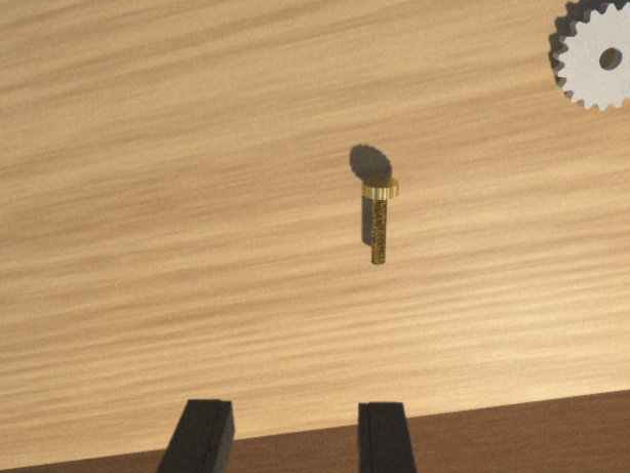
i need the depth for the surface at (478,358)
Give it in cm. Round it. 40cm.
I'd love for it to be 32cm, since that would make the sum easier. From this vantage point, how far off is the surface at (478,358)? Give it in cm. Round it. 40cm.
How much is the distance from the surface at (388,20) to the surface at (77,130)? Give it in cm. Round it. 21cm.
